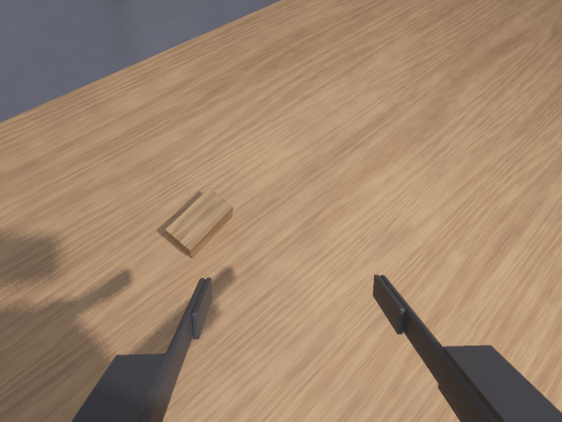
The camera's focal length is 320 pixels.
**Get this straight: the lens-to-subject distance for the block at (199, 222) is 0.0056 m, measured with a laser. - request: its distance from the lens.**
Roughly 0.26 m. The 0.0056 m figure must have the wrong number or unit.

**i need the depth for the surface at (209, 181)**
0.303 m

